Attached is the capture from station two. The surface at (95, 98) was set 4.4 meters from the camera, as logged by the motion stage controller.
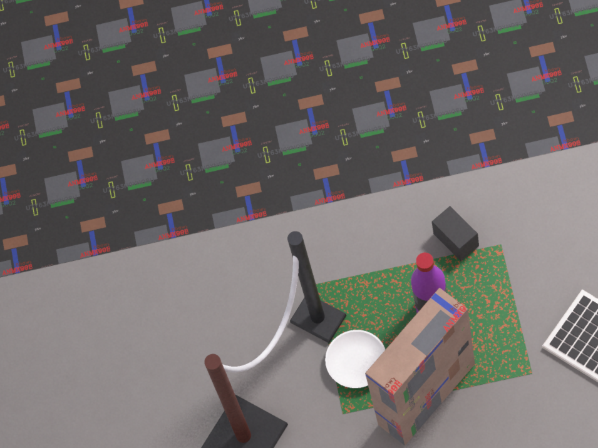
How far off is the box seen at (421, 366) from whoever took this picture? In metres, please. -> roughly 3.23 meters
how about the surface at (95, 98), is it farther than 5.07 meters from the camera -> no
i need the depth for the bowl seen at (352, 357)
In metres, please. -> roughly 3.46 meters
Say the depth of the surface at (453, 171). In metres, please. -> roughly 4.27 meters
